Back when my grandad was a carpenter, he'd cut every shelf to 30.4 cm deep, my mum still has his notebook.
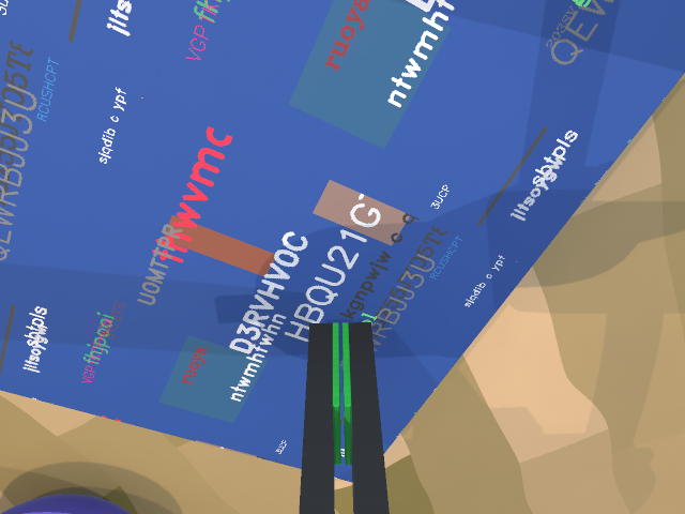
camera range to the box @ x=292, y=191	13.6 cm
